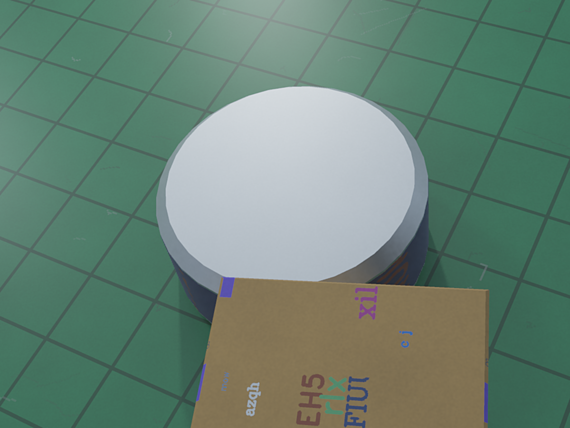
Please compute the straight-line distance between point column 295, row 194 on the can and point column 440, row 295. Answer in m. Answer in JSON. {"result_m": 0.081}
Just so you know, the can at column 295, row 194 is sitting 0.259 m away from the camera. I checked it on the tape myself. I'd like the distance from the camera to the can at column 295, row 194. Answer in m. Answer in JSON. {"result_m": 0.259}
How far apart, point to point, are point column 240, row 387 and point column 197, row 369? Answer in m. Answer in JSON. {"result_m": 0.082}
